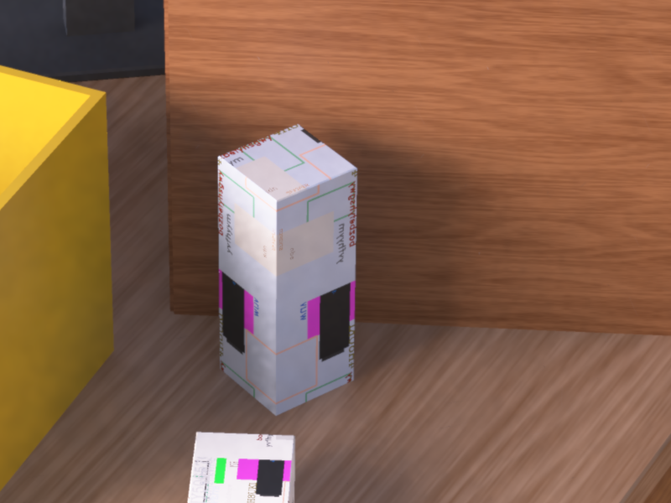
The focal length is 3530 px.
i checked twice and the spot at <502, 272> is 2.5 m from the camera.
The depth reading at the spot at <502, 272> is 2.5 m.
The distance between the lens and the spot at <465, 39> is 2.39 m.
